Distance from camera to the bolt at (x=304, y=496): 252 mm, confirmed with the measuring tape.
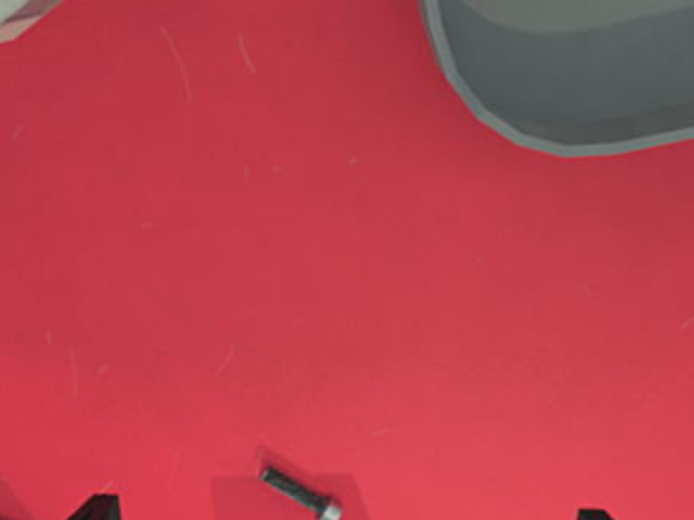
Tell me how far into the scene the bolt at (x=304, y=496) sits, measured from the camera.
252 mm
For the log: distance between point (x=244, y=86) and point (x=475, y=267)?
86 mm
